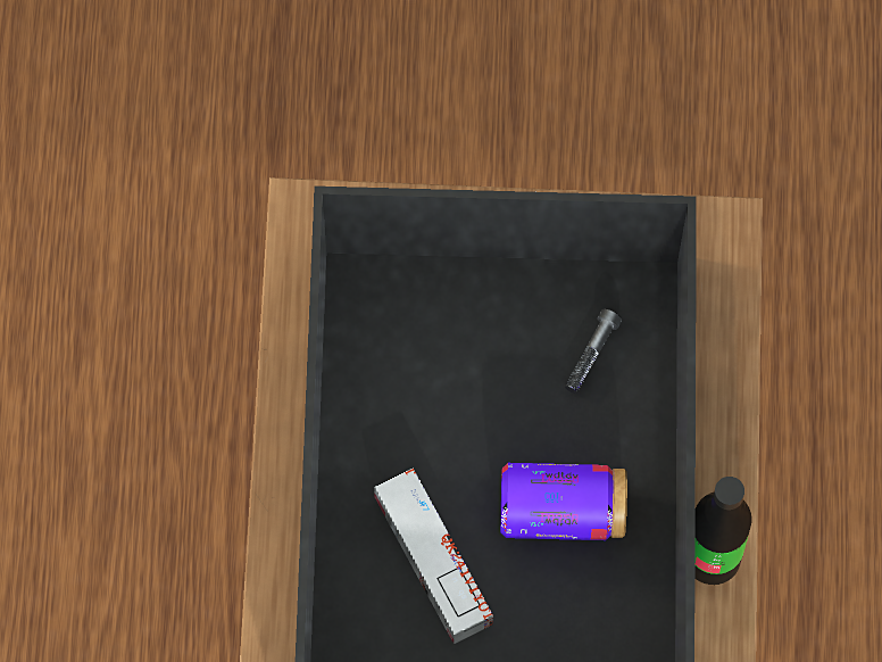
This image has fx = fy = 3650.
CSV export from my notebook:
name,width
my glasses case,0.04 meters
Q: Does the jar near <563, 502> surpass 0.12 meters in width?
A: no
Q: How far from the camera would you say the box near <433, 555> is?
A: 3.83 meters
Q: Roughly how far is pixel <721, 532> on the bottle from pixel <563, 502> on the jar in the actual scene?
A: 0.19 meters
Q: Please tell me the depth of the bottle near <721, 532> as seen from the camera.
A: 3.72 meters
